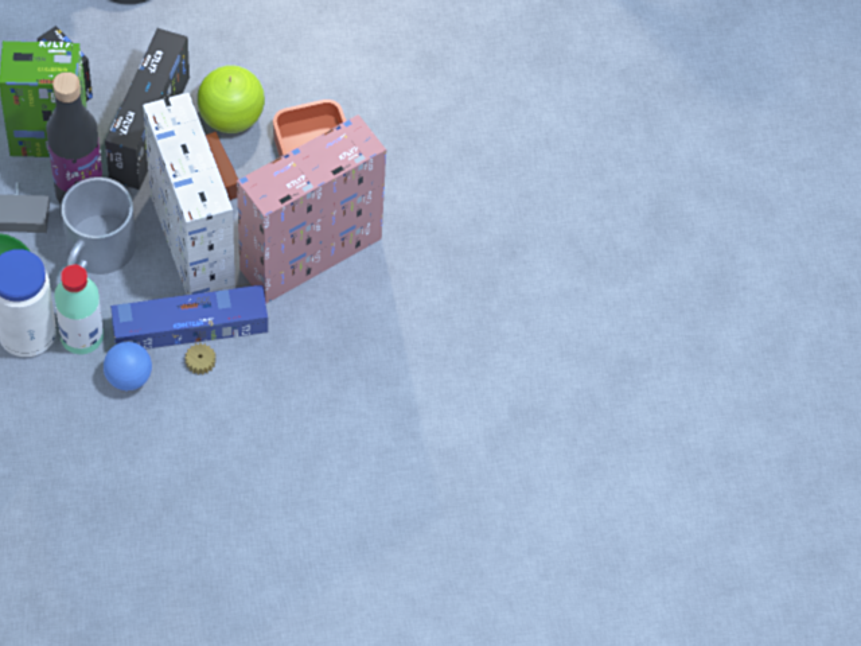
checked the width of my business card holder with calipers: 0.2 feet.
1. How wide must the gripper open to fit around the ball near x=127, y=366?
0.2 feet
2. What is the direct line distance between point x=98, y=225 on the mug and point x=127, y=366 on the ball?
0.8 feet
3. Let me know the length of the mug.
0.4 feet
